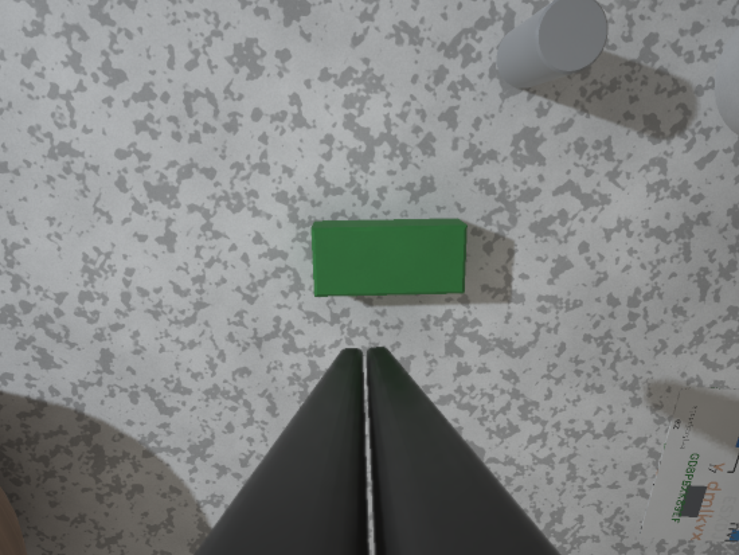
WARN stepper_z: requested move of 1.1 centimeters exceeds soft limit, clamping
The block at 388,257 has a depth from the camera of 19.2 centimeters.
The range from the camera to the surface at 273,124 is 19.8 centimeters.
